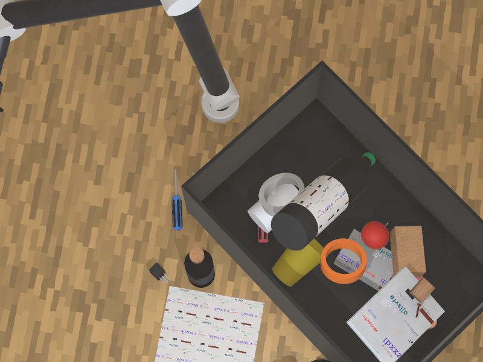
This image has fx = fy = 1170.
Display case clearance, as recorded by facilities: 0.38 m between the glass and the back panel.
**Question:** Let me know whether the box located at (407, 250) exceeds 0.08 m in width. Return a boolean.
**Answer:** false

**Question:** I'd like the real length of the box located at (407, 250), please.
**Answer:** 0.09 m

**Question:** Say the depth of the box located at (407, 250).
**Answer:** 2.47 m

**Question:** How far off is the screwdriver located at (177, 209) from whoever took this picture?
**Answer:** 2.6 m

